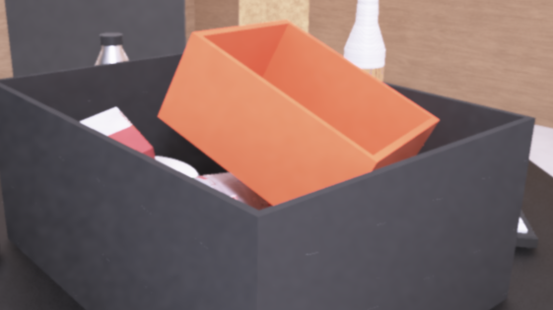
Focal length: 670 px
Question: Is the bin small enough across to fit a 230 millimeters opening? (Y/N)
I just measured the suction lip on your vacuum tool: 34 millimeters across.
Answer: Y

